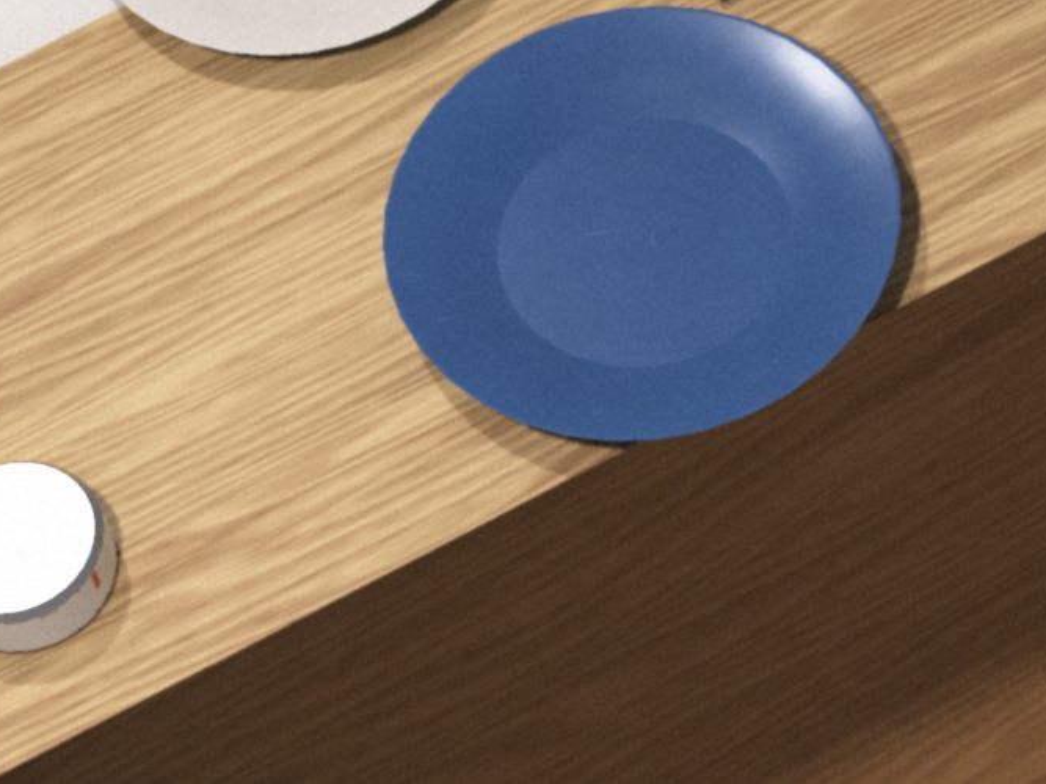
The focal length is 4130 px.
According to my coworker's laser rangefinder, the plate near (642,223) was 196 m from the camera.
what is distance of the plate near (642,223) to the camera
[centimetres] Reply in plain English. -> About 196 cm, going by the photo. Is 196 m a typo?
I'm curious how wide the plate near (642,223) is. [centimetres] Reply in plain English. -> Just about 24 cm.
